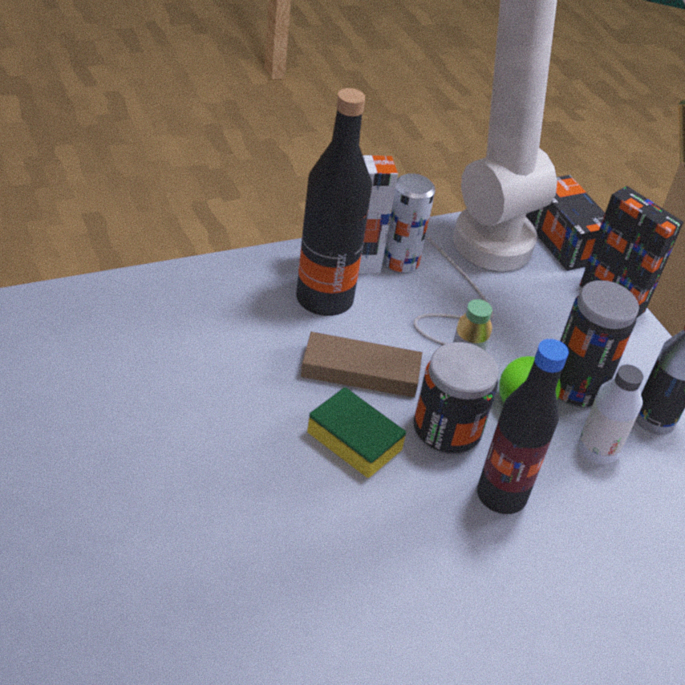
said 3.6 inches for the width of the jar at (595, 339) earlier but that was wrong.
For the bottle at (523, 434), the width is 2.3 inches.
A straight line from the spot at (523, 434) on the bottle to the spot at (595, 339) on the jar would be 7.9 inches long.
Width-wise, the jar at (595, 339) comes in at 3 inches.
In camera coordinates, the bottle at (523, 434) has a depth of 41 inches.
